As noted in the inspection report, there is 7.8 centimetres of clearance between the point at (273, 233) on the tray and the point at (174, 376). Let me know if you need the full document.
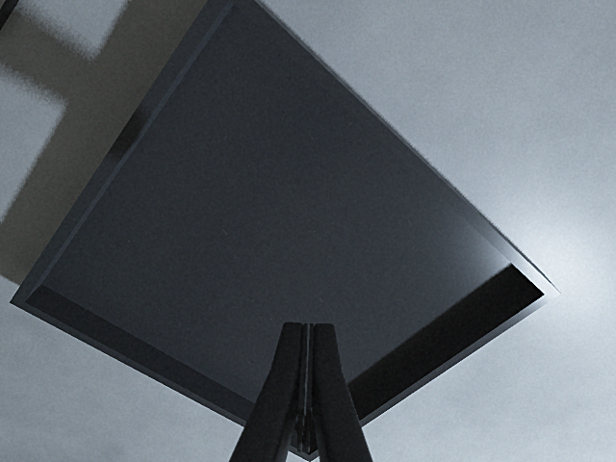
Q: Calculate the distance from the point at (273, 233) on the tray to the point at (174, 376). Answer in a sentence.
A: It comes to 7.8 centimetres.
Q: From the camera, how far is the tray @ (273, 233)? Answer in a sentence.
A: The depth is 14.5 centimetres.
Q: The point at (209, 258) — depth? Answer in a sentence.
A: It's 15 centimetres away.
